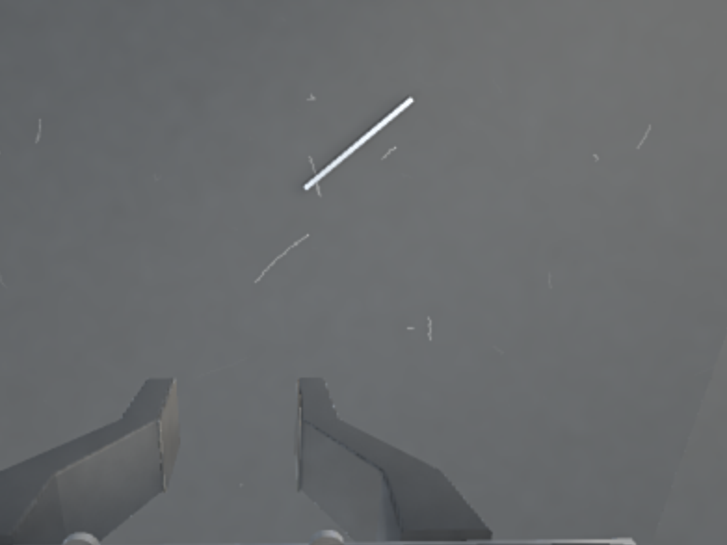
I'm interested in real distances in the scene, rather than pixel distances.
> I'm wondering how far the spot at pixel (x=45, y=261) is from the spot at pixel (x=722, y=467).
1510 mm
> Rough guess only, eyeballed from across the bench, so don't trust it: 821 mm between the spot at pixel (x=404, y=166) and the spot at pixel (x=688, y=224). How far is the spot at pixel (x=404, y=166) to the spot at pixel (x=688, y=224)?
181 mm
